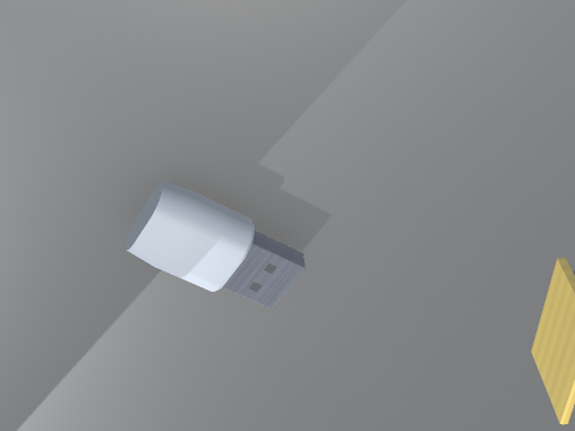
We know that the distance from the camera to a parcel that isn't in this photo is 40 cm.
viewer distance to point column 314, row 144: 13 cm
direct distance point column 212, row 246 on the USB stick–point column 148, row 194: 1.6 cm
